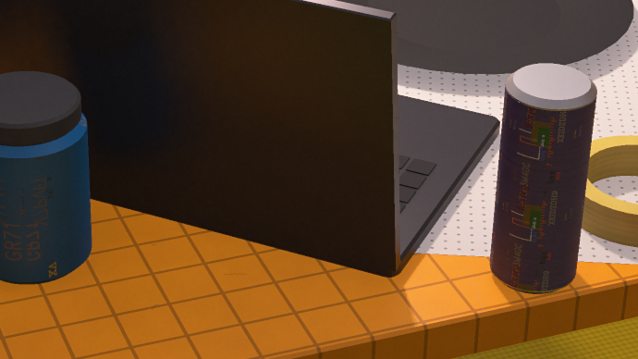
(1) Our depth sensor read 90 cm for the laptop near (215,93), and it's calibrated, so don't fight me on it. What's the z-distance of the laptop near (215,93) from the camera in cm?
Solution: 90
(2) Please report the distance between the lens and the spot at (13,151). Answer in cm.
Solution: 87.6
